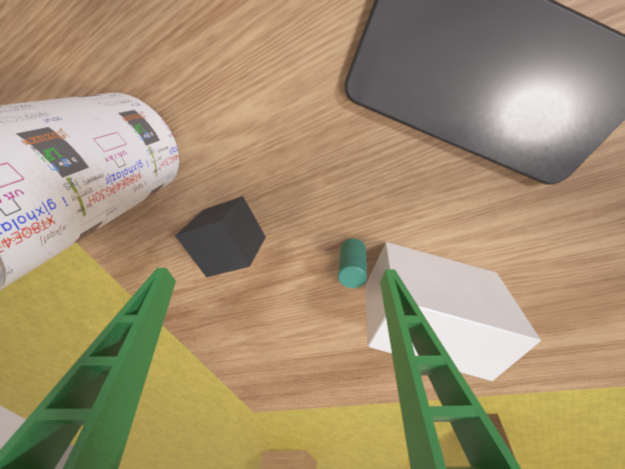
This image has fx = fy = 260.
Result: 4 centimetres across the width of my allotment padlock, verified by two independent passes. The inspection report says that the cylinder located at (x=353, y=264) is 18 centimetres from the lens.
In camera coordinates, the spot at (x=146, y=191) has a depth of 17 centimetres.
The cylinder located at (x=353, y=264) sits 18 centimetres from the camera.
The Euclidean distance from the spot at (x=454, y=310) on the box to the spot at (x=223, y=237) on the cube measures 15 centimetres.
